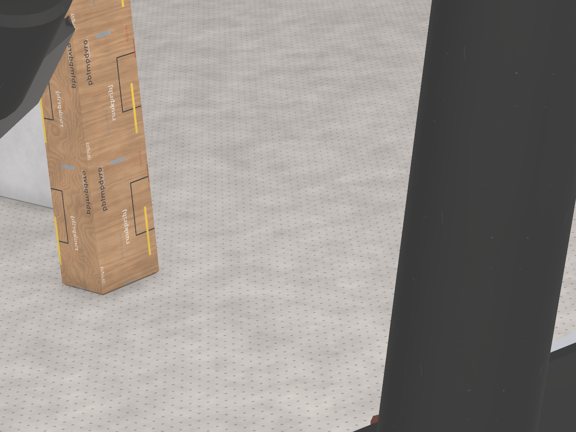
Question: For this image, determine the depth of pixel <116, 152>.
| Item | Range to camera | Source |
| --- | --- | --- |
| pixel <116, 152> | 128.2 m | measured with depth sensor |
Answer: About 128.2 inches, going by the photo. Is 128.2 m a typo?

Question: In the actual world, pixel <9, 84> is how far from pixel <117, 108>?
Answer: About 96.5 inches.

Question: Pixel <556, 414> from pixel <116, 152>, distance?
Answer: About 89 inches.

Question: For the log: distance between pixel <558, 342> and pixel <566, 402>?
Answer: About 12.9 inches.

